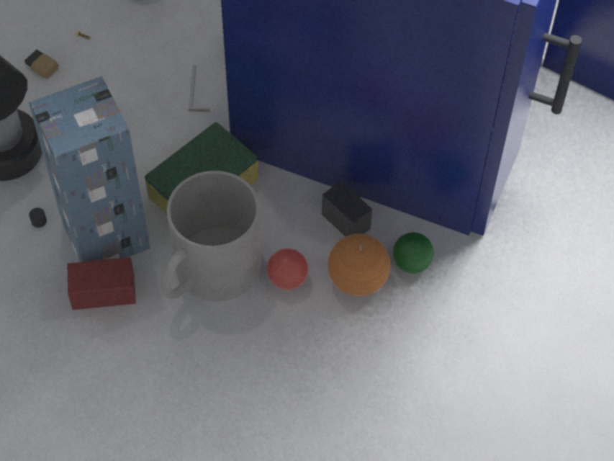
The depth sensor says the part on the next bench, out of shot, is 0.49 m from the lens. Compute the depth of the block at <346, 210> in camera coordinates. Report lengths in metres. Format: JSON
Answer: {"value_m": 1.37}
